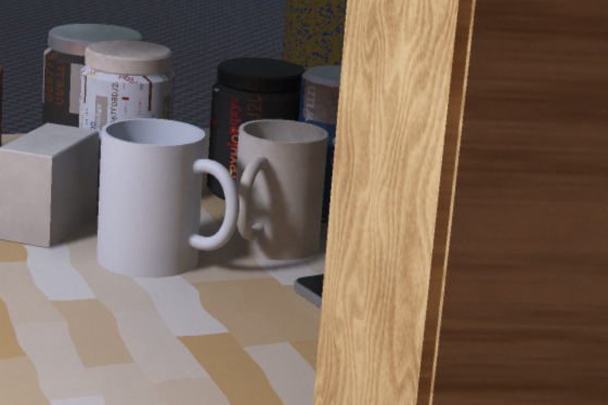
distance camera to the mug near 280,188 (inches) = 42
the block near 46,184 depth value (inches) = 42
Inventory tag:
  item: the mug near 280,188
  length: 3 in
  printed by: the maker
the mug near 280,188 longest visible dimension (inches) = 3
